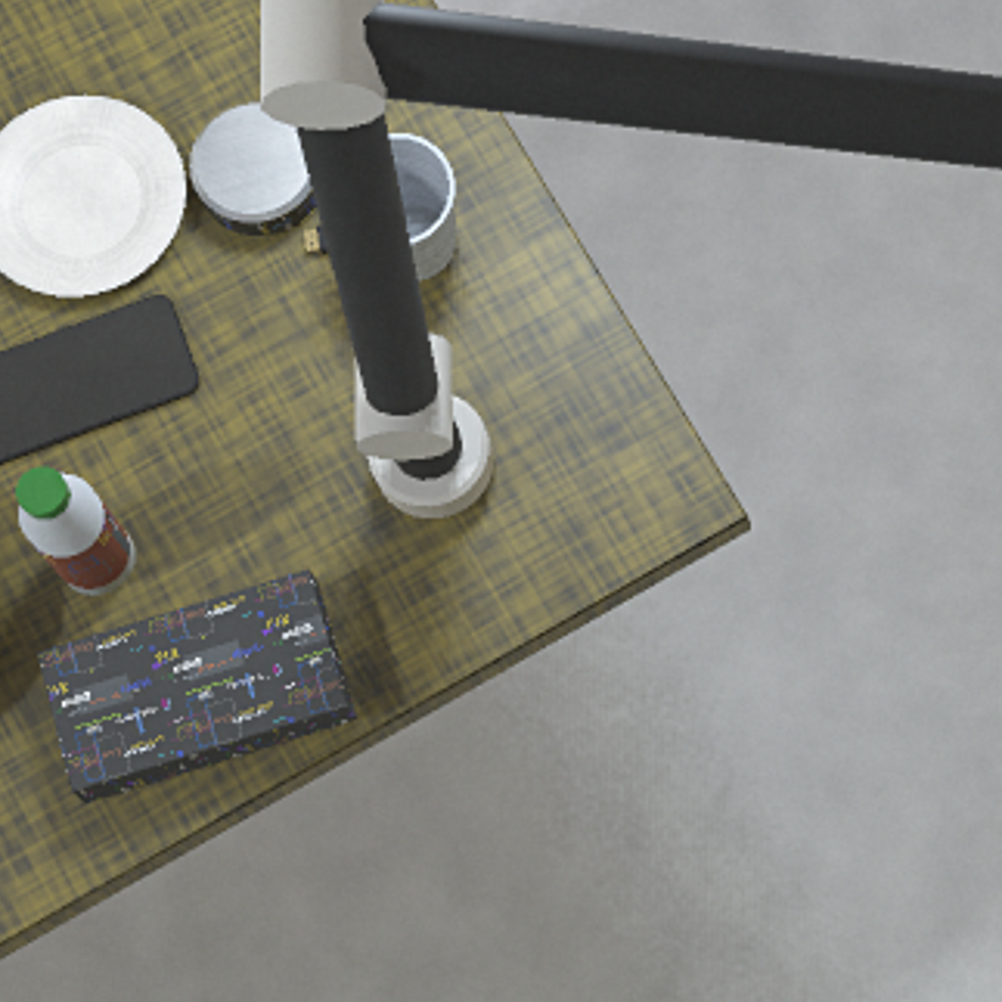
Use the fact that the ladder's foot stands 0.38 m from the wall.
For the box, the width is 0.1 m.
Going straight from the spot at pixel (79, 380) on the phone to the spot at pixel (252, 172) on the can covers 0.17 m.
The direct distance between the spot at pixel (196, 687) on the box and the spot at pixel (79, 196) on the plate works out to 0.36 m.
